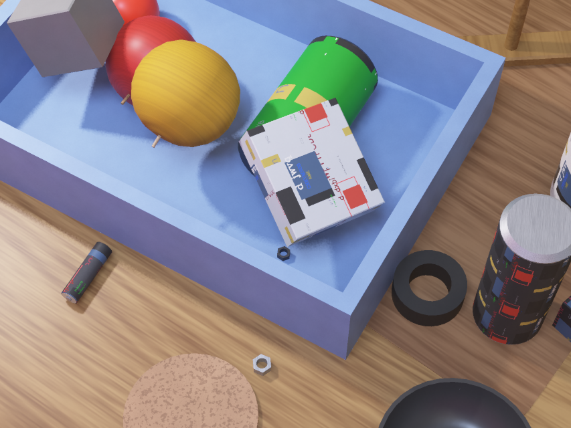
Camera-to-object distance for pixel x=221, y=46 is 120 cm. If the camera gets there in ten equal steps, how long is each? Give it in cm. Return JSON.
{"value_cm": 12}
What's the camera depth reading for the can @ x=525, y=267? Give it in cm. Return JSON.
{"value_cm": 89}
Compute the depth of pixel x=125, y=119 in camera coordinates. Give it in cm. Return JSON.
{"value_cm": 115}
